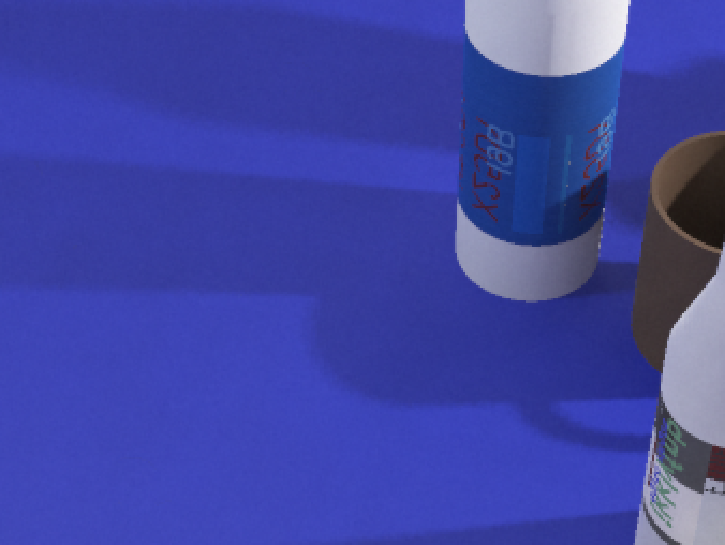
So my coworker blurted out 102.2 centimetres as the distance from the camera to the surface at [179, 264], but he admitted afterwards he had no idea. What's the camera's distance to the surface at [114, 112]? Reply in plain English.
The camera sees the surface at [114, 112] at a depth of 103.8 centimetres.
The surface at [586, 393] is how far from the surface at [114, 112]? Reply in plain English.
The surface at [114, 112] and the surface at [586, 393] are 32.9 centimetres apart.
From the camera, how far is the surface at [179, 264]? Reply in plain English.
The depth of the surface at [179, 264] is 95.3 centimetres.
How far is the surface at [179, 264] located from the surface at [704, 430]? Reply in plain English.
From the surface at [179, 264] to the surface at [704, 430] it is 33.7 centimetres.
